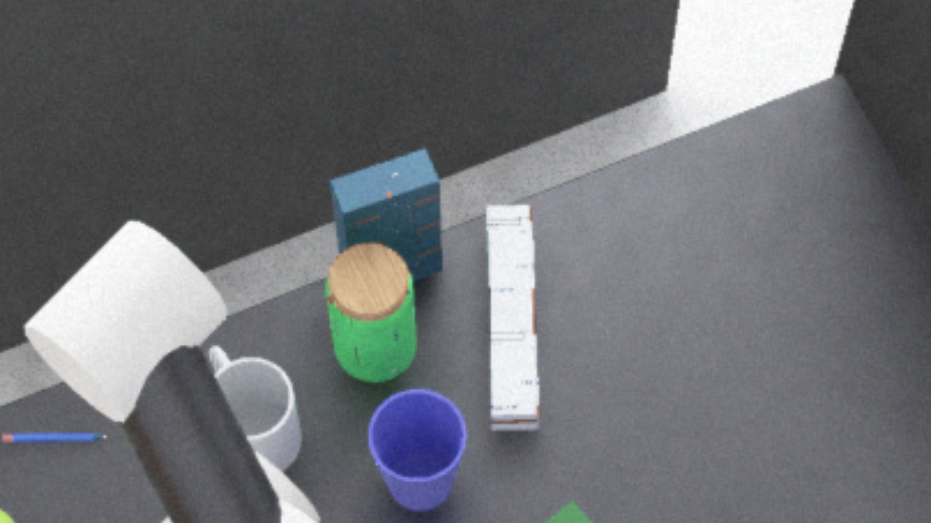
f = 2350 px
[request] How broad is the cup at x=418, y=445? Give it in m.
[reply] Just about 0.08 metres.
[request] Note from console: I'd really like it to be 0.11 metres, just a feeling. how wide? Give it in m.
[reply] Around 0.08 metres across.
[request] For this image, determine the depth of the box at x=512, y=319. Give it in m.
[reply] Looks like 2.13 metres.
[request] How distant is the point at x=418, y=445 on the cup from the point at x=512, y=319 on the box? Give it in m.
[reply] About 0.14 metres.
